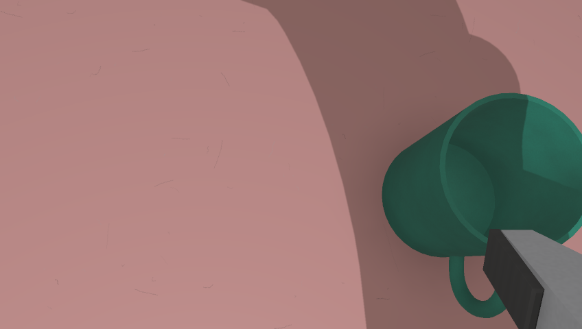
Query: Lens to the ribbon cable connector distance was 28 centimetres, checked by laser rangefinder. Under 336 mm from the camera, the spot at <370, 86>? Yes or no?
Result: no
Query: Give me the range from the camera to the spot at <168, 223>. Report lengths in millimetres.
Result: around 374 mm
